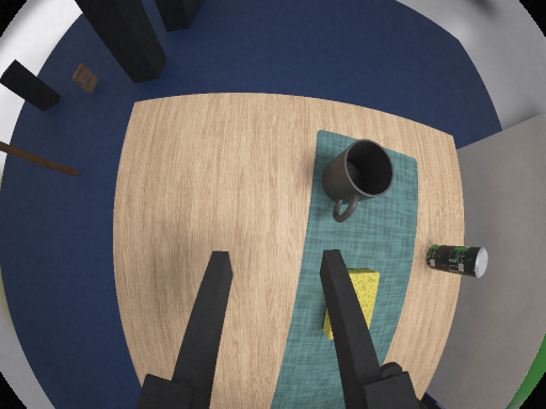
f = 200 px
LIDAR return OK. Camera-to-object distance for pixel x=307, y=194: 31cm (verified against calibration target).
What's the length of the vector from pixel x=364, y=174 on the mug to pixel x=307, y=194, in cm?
10.4cm.
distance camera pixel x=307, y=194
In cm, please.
31cm.
